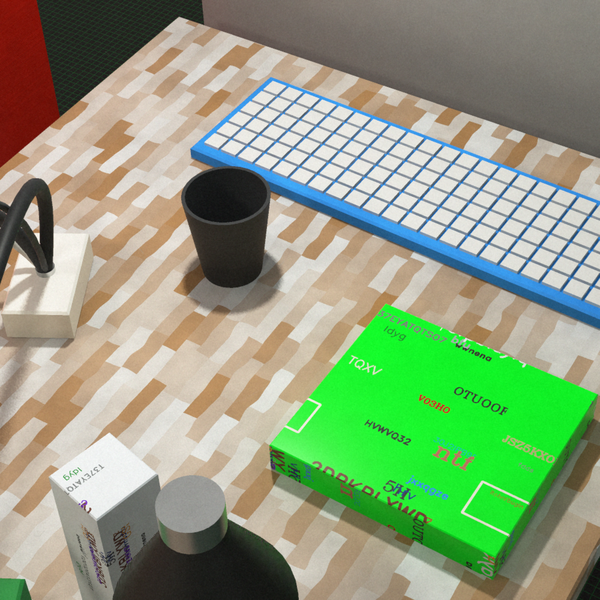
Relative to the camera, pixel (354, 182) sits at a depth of 115.3 cm.
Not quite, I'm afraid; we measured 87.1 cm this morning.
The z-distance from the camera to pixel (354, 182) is 87.1 cm.
